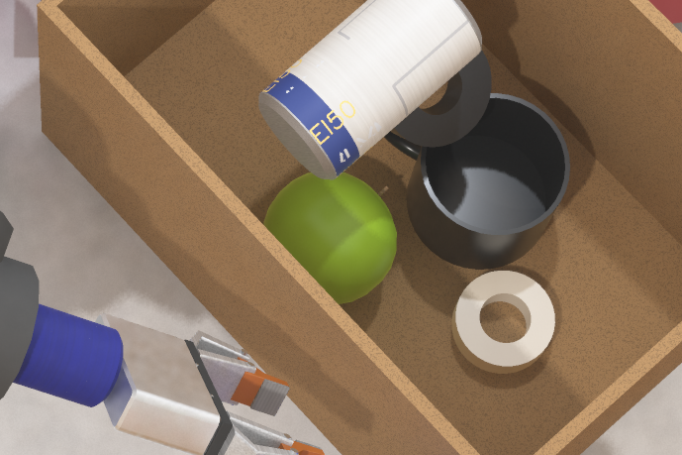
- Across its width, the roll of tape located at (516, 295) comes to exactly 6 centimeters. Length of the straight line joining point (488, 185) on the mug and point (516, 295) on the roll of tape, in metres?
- About 0.08 m
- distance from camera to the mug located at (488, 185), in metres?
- About 1.7 m
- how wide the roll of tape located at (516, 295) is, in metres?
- 0.06 m
